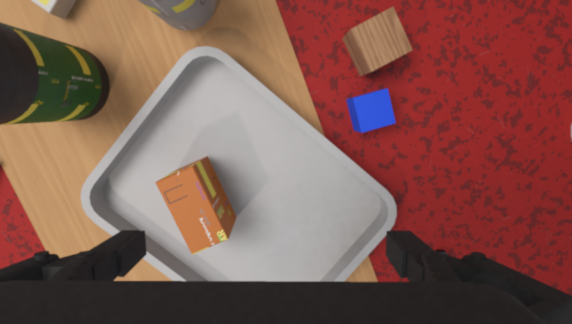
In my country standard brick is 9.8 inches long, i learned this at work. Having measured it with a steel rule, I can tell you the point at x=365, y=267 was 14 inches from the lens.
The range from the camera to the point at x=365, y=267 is 14 inches.
